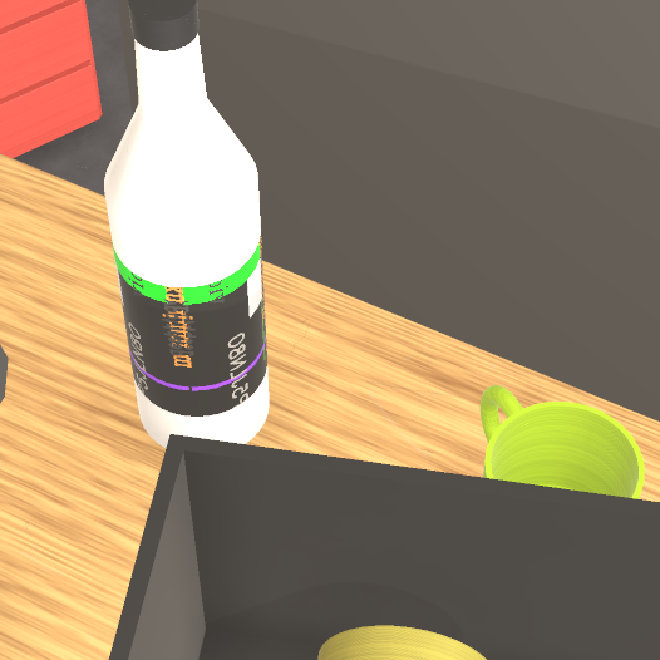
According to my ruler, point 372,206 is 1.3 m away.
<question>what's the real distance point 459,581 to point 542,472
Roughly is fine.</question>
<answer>About 0.15 m.</answer>
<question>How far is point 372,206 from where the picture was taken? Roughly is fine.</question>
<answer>1.3 m.</answer>
